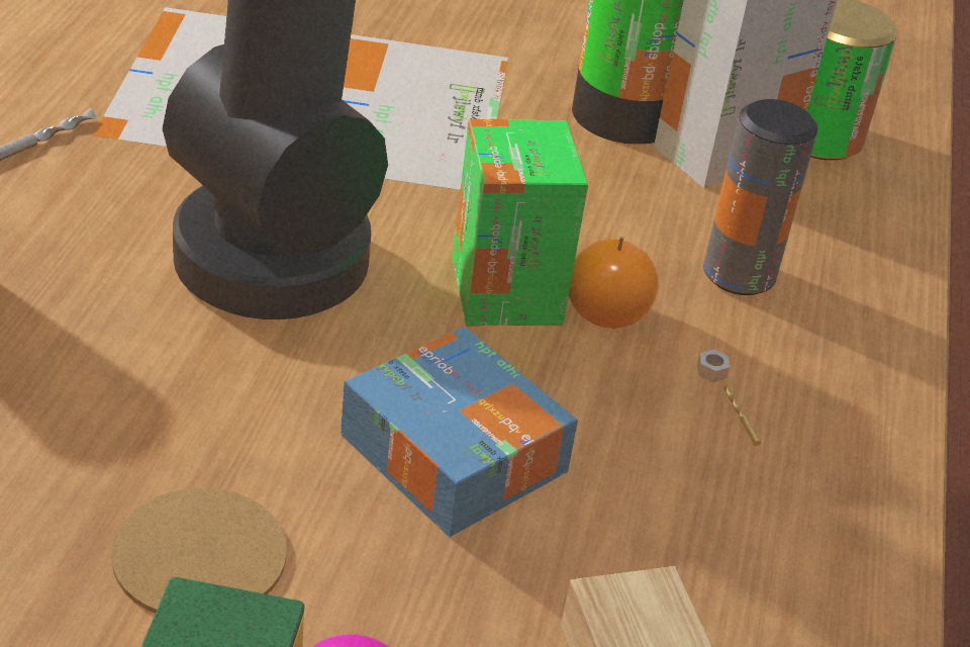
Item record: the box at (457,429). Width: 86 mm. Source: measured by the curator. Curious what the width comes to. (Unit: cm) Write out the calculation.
Real size = 8.6 cm (from the question)
So the width is 8.6 cm.
